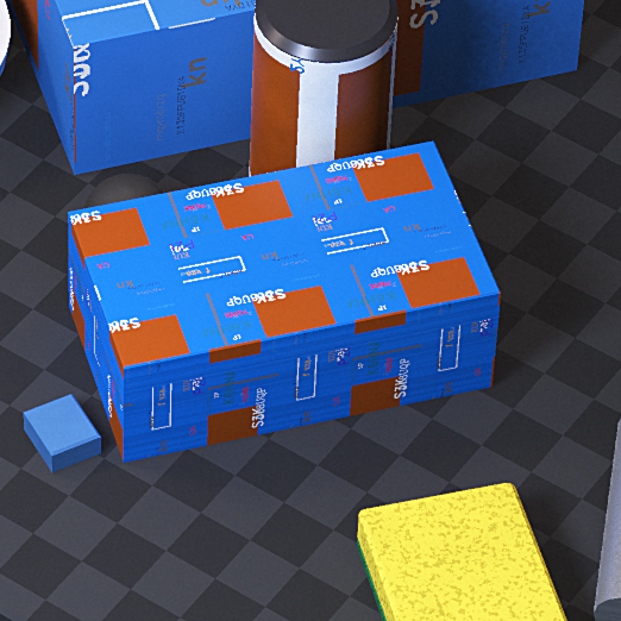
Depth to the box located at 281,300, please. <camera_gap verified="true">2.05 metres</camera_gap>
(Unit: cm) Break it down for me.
Distance = 205.0 cm (your figure)
There's nothing to calculate: the depth is 205.0 cm.
